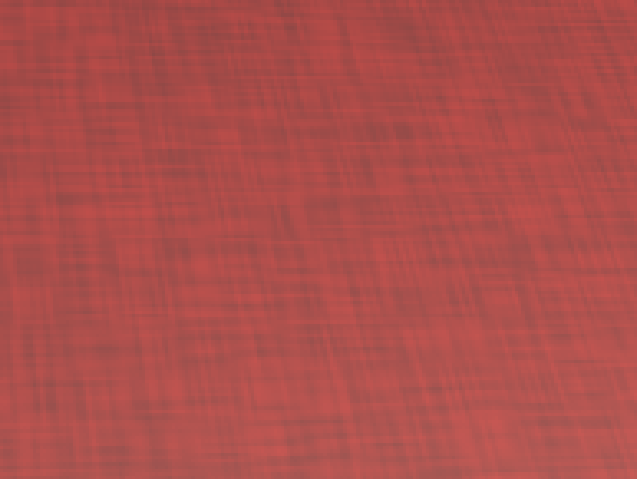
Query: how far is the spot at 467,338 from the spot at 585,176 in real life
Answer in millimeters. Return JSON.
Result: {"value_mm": 89}
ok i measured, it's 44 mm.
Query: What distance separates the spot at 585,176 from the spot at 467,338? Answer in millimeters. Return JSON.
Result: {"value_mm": 44}
